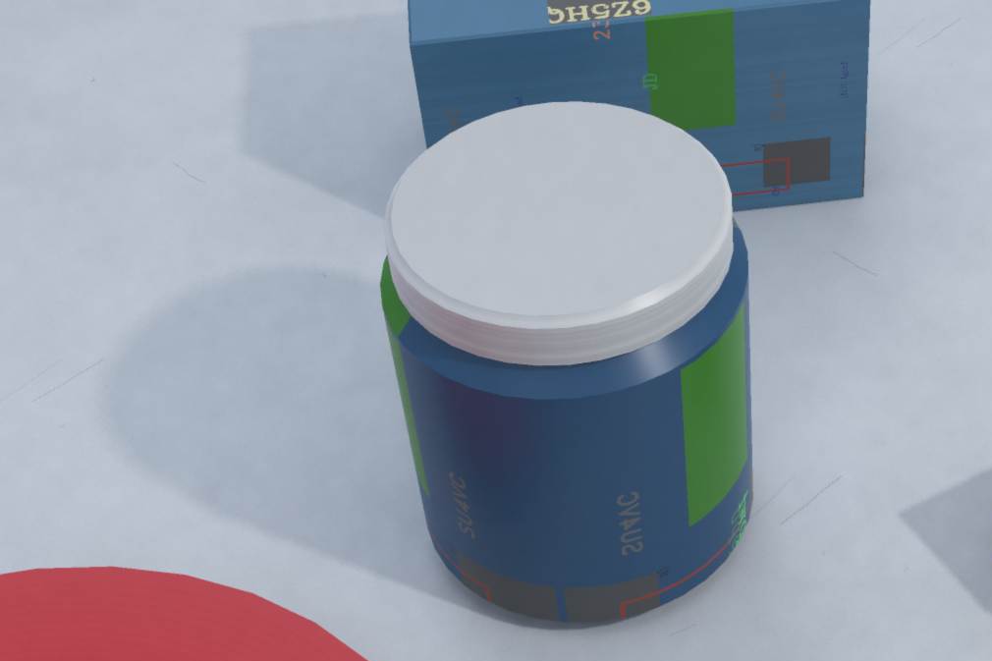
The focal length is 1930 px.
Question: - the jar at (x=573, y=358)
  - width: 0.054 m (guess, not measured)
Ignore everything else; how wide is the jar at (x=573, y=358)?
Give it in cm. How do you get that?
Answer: Depth ≈ 44.9 cm
Edges: (395, 367), (750, 356)
Apparent size = √((750 - 395)² + (367 - 356)²) = 355 px
Physical size = depth × apparent size / focal length = 44.9 × 355 / 1930 = 8.3 cm
